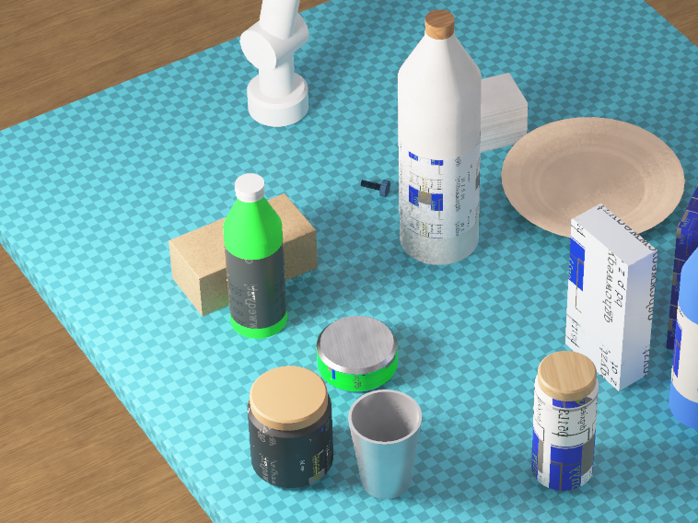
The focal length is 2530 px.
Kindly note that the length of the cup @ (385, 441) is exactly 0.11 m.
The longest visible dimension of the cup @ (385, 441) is 0.11 m.
